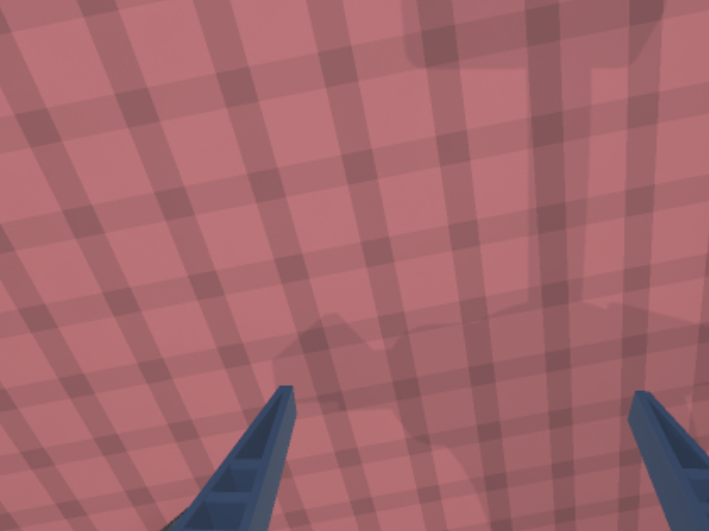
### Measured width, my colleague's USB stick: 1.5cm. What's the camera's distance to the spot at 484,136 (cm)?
approx. 16.2cm

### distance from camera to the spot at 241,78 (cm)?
approx. 15.6cm

